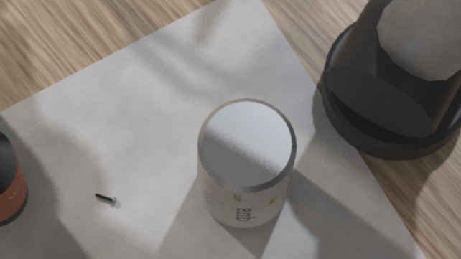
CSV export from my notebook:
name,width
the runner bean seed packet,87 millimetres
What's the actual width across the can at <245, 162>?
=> 71 millimetres
